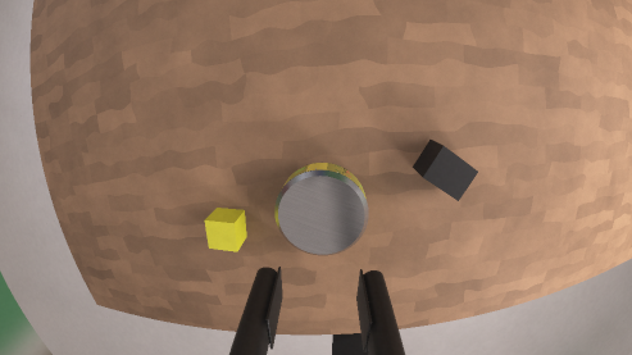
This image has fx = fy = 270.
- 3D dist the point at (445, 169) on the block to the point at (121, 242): 16 inches
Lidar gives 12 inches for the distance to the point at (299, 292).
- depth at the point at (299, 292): 12 inches
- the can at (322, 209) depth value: 9 inches
